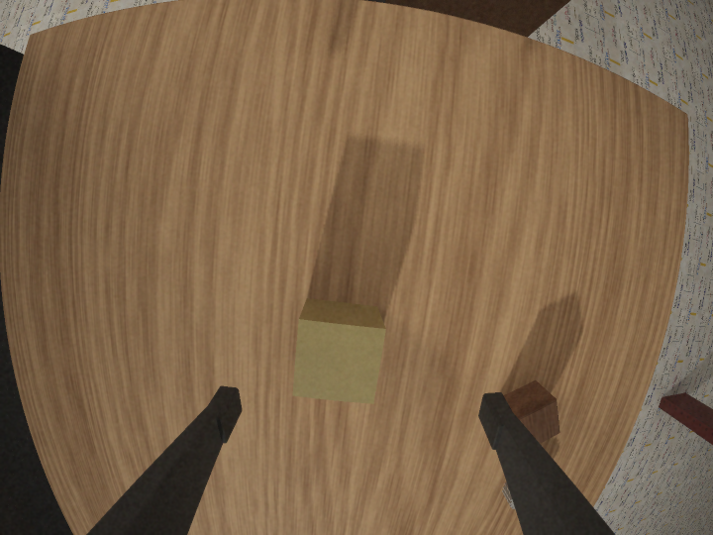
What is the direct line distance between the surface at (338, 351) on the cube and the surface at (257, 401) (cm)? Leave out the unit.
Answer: 8.9
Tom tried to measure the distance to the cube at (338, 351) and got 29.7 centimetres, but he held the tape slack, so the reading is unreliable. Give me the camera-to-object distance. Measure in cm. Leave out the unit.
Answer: 17.3
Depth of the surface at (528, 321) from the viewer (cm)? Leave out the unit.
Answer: 22.1
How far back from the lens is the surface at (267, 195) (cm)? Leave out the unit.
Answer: 20.1
